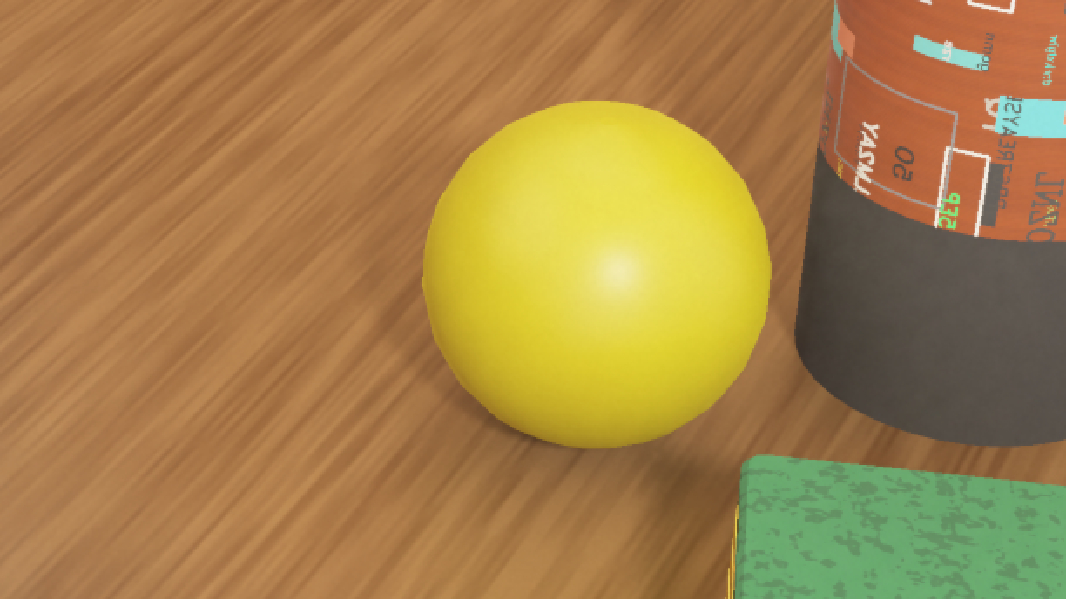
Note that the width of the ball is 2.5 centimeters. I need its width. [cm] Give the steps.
Real size ≈ 2.5 cm (from the question)
Answer: 2.5 cm
